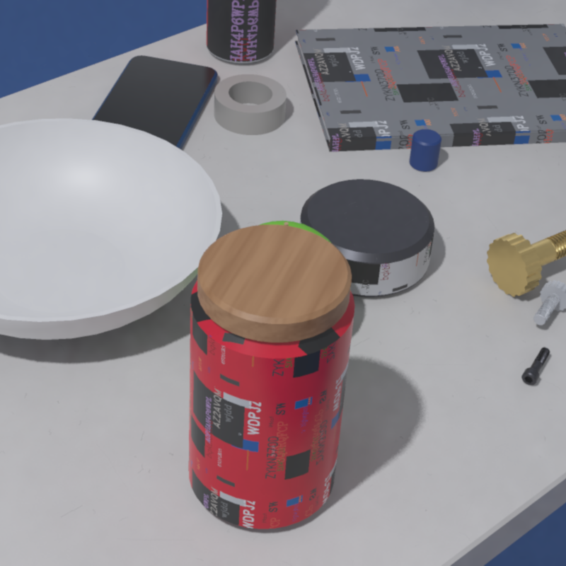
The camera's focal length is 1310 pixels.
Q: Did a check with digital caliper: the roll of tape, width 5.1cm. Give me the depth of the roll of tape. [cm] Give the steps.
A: Real size: about 5.1 cm (given)
Edge pixels: (214, 104), (285, 104)
Size in the image = 285 - 214 = 71 px
Distance from the camera = focal length * real size / size in the image = 1310 * 5.1 / 71 = 94.1 cm
